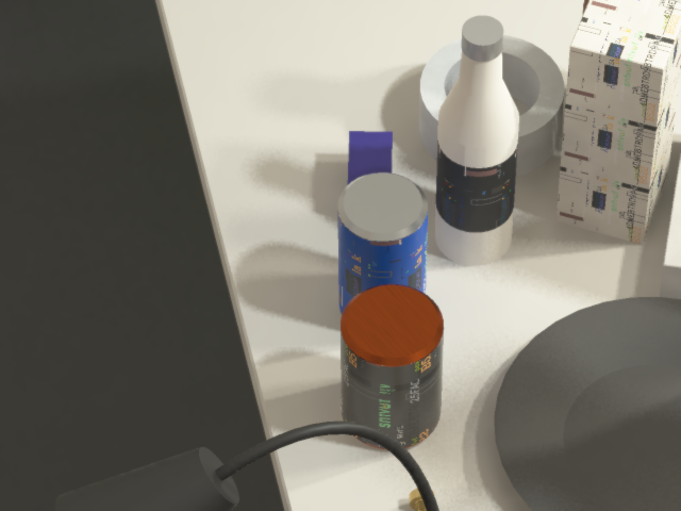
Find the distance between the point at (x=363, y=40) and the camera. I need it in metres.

2.37 m or so.

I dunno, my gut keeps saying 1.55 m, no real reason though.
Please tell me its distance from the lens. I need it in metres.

2.37 m or so.

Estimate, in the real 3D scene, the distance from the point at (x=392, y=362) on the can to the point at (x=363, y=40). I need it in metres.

approx 0.43 m

